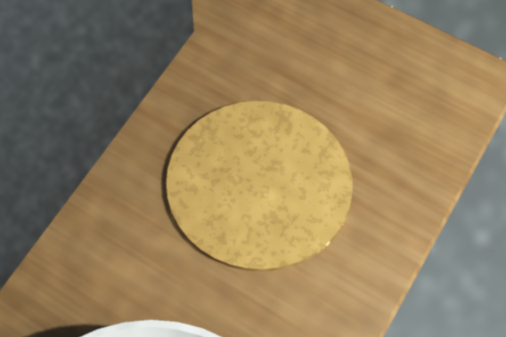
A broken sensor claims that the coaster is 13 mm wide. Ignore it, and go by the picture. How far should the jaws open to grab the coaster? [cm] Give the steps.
Distance from the camera ≈ 39.7 cm
Opposite edges: (167, 186), (351, 186)
Span in the image = 351 - 167 = 184 px
Focal length ≈ 750 px
True span = distance from the camera × span in the image / focal length = 39.7 × 184 / 750 = 9.7 cm
